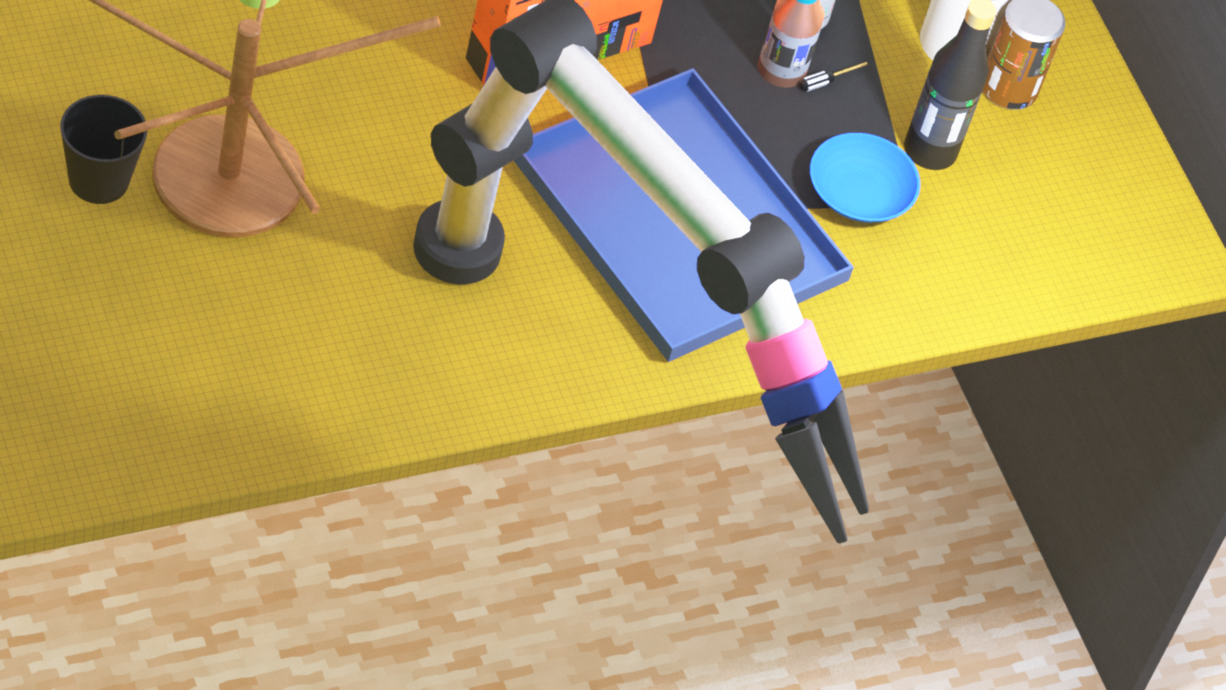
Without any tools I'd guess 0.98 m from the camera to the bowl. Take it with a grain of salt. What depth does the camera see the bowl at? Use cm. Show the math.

True span ≈ 11.6 cm
Edge pixels: (811, 177), (919, 177)
Span in pixels = 919 − 811 = 108 px
Focal length ≈ 3930 px
Depth = focal length × true span / span in pixels = 3930 × 11.6 / 108 = 422.1 cm
